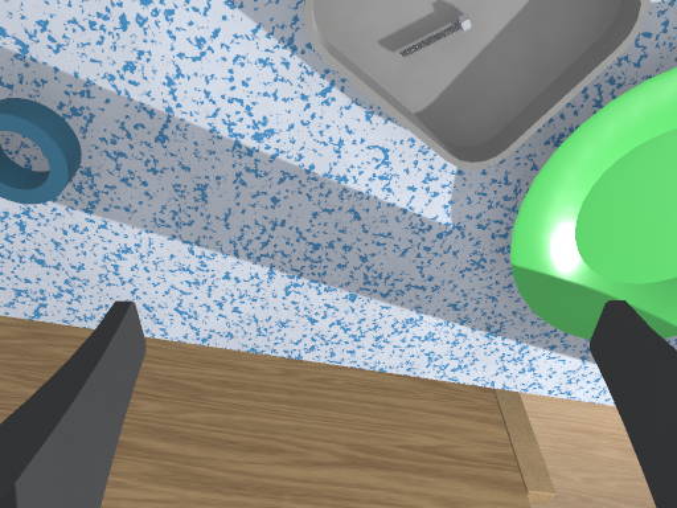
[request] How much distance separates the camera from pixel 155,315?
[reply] 35.1 cm.
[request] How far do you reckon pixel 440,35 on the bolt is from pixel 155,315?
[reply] That's roughly 24.4 cm.
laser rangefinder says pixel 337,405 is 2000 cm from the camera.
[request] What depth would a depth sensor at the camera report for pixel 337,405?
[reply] That 2000 cm doesn't fit this picture. I'd estimate 68.4 cm.
